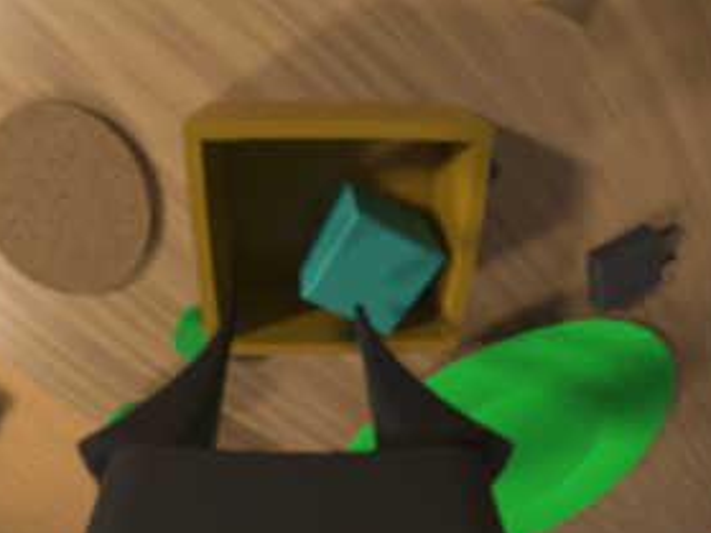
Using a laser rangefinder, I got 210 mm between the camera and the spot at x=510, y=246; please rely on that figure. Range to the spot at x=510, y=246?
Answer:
210 mm
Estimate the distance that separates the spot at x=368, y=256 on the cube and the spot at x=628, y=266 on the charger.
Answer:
144 mm
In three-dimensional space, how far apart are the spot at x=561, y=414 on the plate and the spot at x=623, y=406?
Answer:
52 mm
